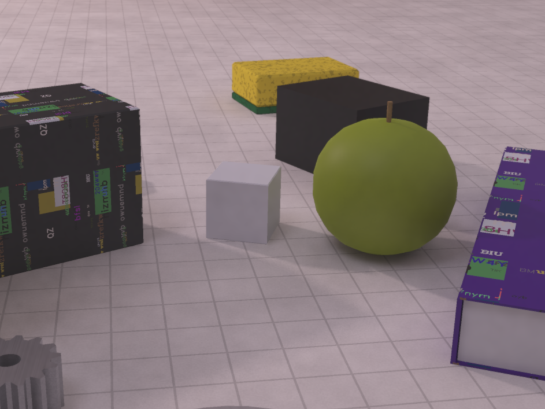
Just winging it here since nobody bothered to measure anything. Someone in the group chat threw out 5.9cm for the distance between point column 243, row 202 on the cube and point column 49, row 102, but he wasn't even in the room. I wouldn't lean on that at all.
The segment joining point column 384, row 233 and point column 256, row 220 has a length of 7.1cm.
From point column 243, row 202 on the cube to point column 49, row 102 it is 10.8cm.
